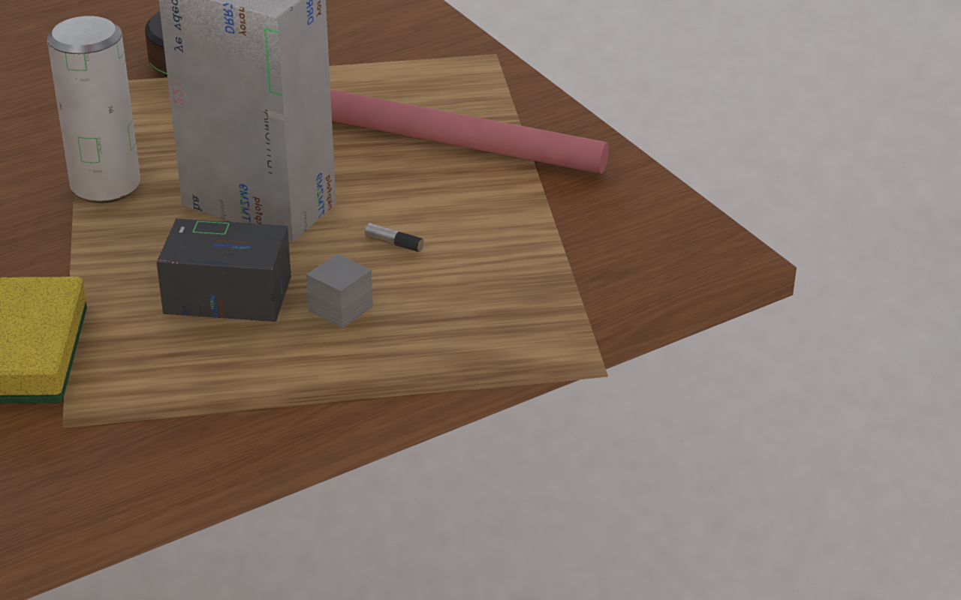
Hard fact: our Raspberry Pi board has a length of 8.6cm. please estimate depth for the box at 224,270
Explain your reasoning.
Real span ≈ 9.5 cm
Edges: (157, 265), (291, 274)
Apparent span = √((291 − 157)² + (274 − 265)²) = 134 px
Focal length ≈ 1770 px
Distance = focal length × real span / apparent span = 1770 × 9.5 / 134 = 125.5 cm
